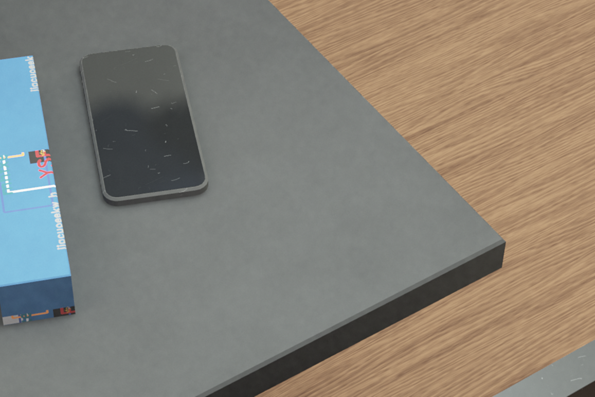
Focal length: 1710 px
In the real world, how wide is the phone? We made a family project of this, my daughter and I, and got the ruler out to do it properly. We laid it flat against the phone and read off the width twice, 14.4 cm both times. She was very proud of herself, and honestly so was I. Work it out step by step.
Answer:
Physical span ≈ 14.4 cm (from the question)
So the width is 14.4 cm.
